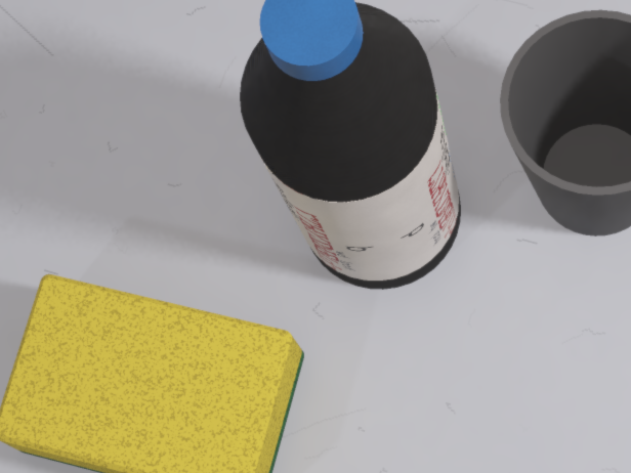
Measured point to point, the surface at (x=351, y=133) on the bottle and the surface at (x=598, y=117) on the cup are 18.3 centimetres apart.
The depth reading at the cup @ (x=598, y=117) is 72.9 centimetres.
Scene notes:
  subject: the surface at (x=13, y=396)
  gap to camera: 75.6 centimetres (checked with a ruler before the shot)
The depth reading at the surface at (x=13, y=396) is 75.6 centimetres.
